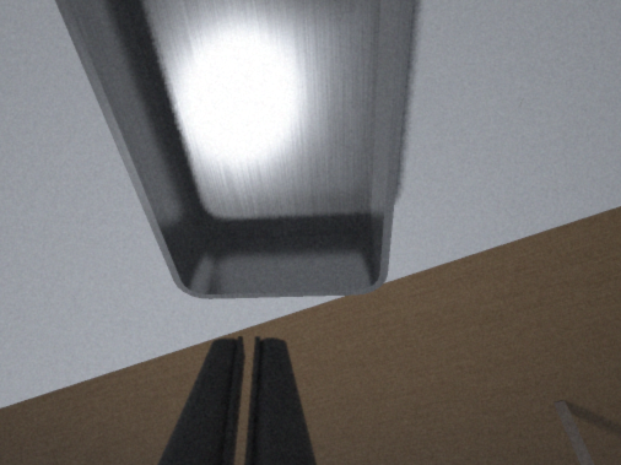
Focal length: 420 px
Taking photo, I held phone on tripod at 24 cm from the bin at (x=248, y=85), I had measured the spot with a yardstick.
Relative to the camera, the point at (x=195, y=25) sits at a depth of 22 cm.
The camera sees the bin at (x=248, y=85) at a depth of 24 cm.
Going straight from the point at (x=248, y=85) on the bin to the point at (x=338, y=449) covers 253 cm.
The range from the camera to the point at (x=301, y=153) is 27 cm.
